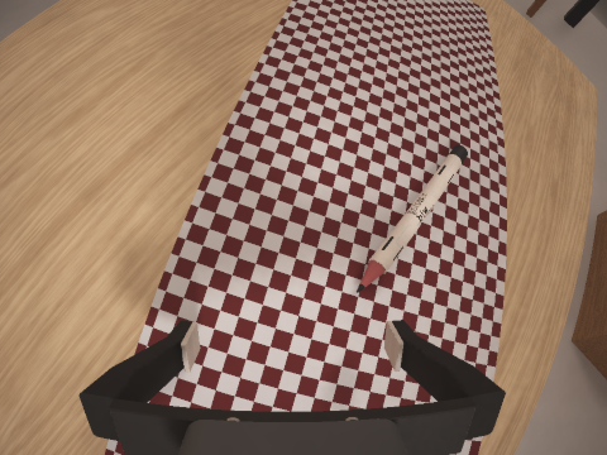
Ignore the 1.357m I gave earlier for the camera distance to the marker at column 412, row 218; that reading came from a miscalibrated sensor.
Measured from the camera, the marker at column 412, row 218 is 0.219m away.
